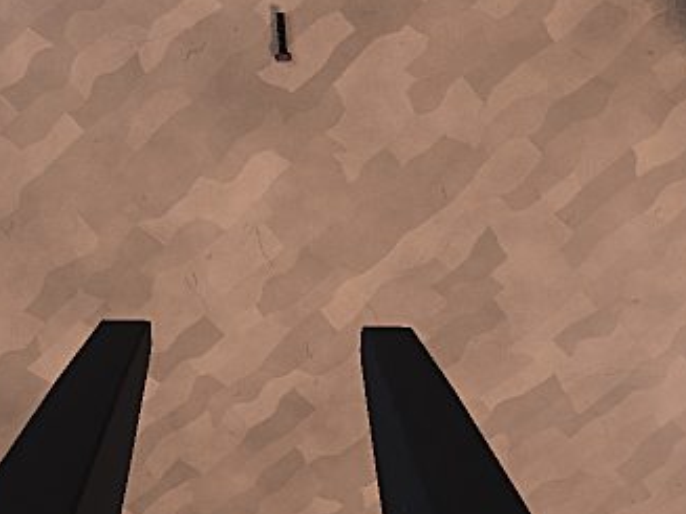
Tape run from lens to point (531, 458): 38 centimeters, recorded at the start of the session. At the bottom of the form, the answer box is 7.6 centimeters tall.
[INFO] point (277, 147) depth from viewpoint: 32.4 centimeters.
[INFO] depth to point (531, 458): 38 centimeters.
